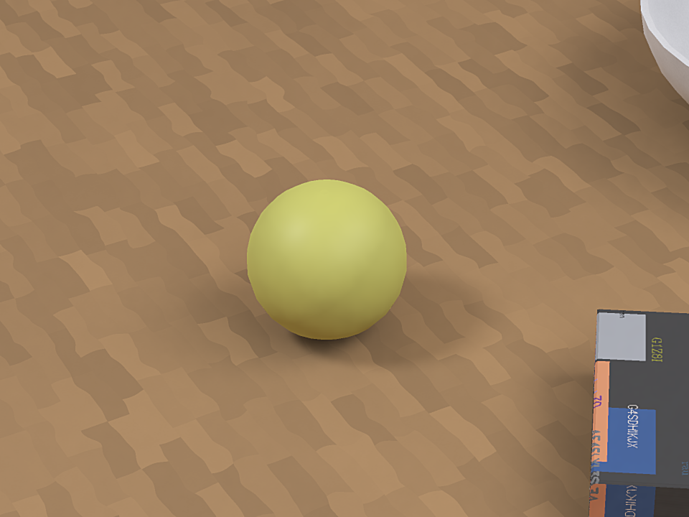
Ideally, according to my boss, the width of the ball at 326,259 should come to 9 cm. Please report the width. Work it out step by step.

Distance ≈ 71.5 cm
Endpoints: (247, 259), (406, 259)
Apparent span = 406 - 247 = 159 px
Focal length ≈ 2050 px
Physical span = distance × apparent span / focal length = 71.5 × 159 / 2050 = 5.5 cm
